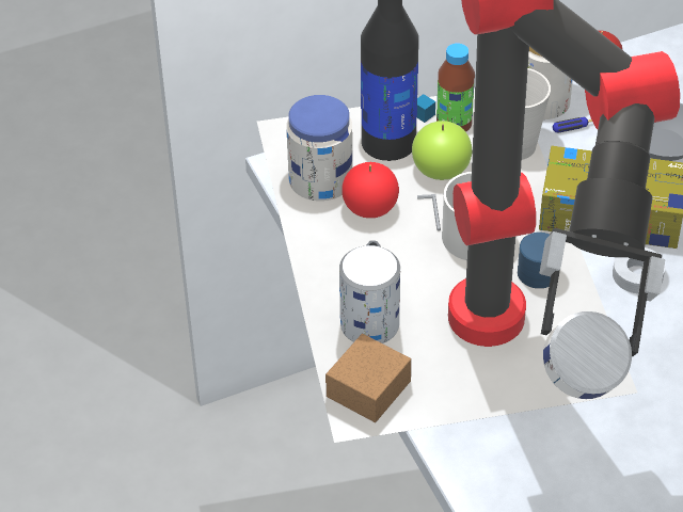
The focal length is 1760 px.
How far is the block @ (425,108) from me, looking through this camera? 2.44 m.
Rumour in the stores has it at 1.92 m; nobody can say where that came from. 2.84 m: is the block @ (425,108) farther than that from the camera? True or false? False.
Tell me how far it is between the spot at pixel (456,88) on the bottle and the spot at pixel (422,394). 0.47 m.
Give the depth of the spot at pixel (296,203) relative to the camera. 2.35 m.
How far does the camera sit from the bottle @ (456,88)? 2.38 m.
